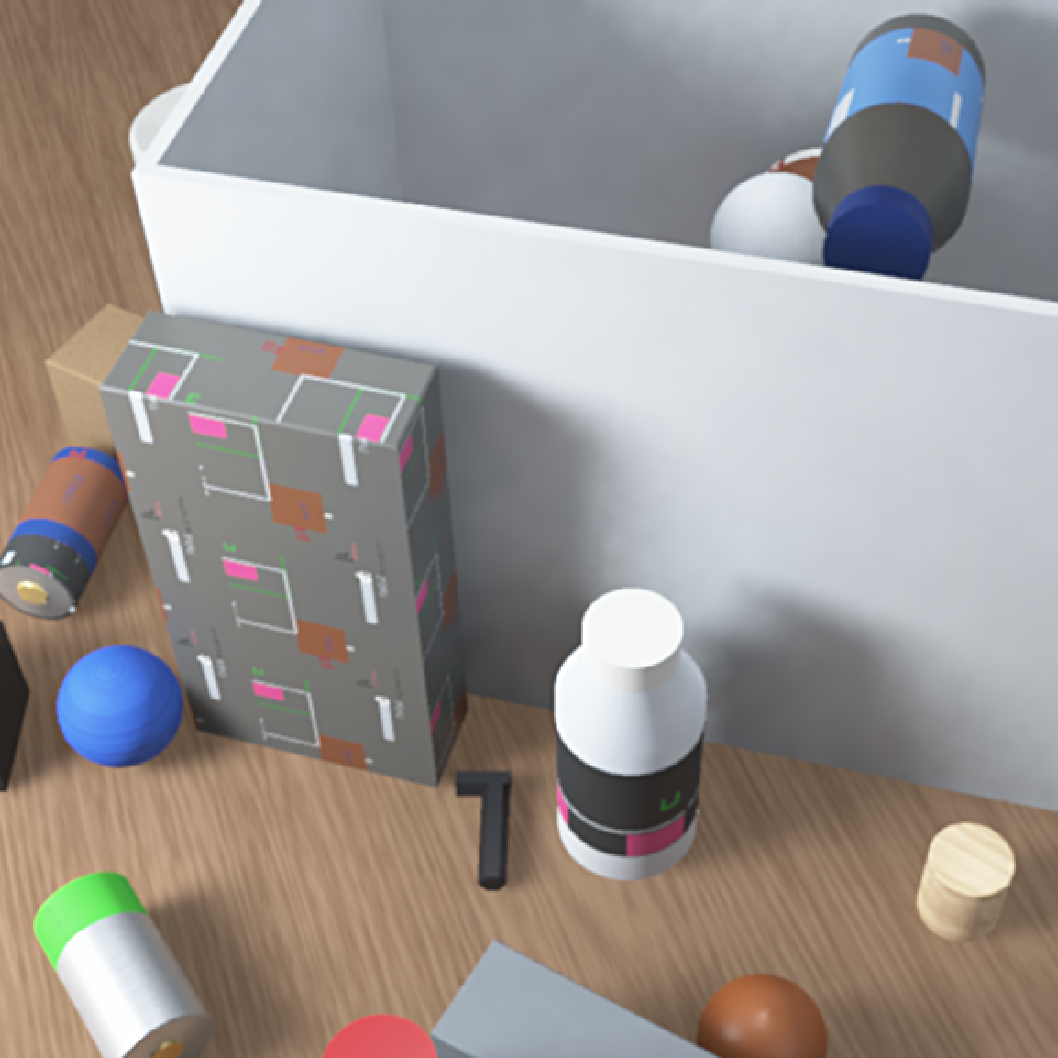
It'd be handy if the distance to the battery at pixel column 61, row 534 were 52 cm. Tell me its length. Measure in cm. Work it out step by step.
Depth ≈ 69.1 cm
Endpoints: (22, 612), (102, 453)
Size in the image = √((102 − 22)² + (612 − 453)²) = 178 px
Focal length ≈ 1810 px
Actual size = depth × size in the image / focal length = 69.1 × 178 / 1810 = 6.8 cm
